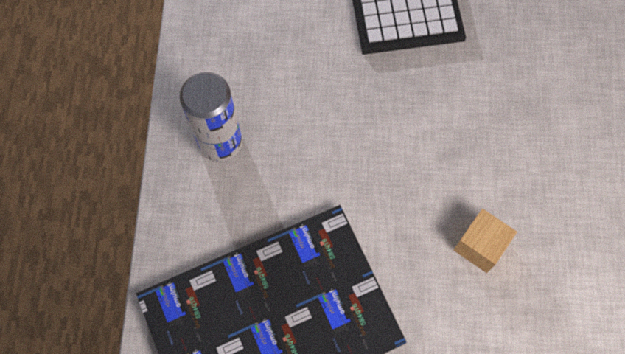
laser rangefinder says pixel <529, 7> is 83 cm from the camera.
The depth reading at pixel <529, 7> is 83 cm.
